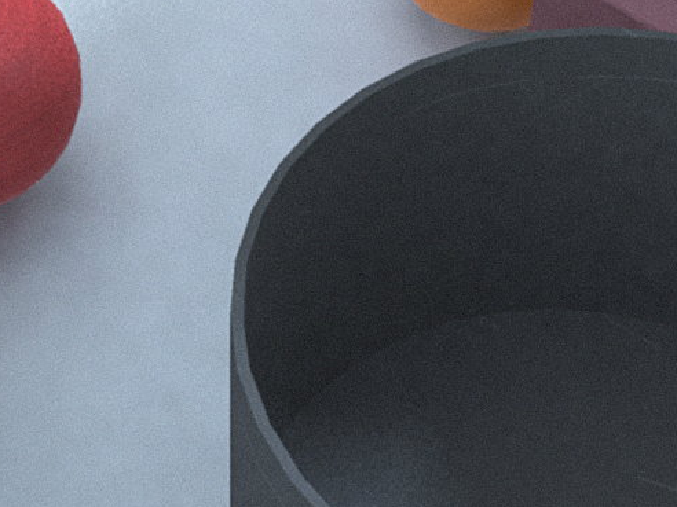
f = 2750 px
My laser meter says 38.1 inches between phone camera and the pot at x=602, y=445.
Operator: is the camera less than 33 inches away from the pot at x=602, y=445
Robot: no
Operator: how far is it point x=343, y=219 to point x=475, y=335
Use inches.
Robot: 4
